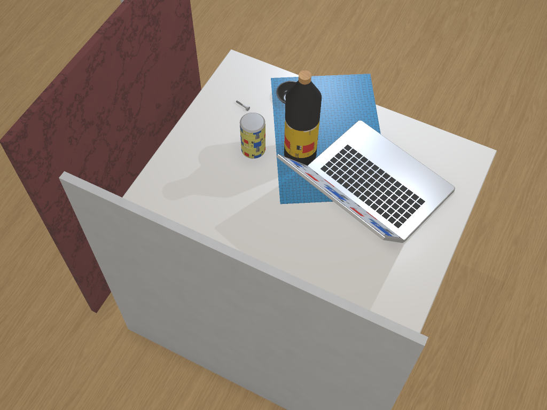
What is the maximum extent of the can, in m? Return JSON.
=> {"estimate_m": 0.13}
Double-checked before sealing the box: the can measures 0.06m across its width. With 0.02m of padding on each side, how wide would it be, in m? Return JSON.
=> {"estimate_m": 0.1}
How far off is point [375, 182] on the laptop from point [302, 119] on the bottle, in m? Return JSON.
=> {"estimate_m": 0.26}
